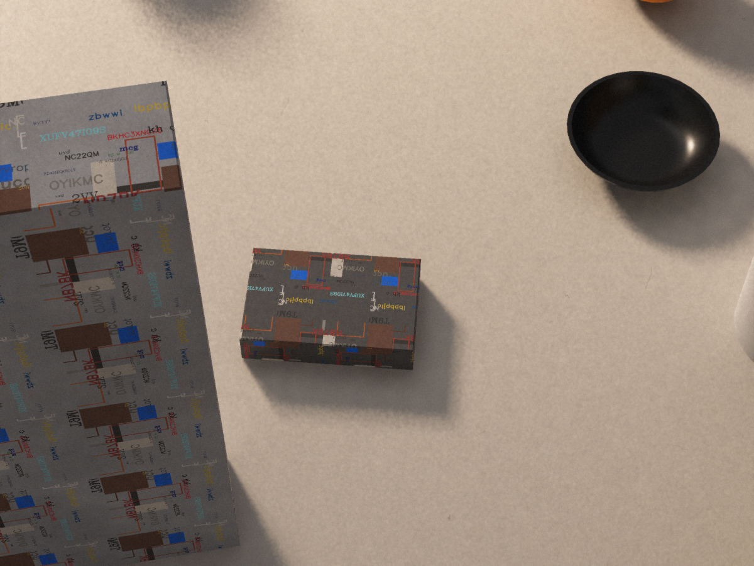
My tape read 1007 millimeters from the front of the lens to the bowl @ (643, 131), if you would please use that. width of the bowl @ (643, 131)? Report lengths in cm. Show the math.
Depth = 100.7 cm (as stated)
Edges: (567, 131), (719, 131)
Span in the image = 719 - 567 = 152 px
Focal length ~ 1620 px
Physical span = depth * span in the image / focal length = 100.7 * 152 / 1620 = 9.4 cm
